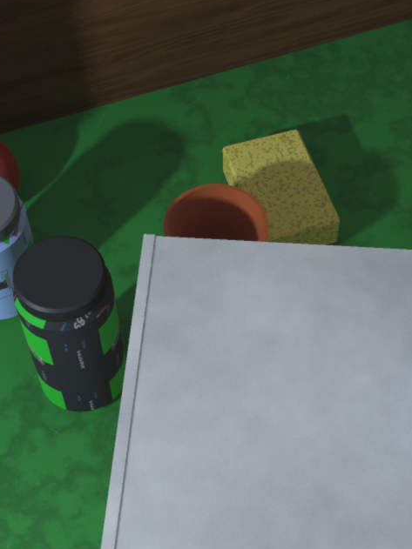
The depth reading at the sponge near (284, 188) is 872 millimetres.
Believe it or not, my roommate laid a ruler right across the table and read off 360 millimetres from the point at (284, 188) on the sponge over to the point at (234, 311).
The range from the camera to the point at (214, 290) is 525 millimetres.
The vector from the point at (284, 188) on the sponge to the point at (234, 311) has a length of 360 millimetres.
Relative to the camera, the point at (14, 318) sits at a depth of 841 millimetres.
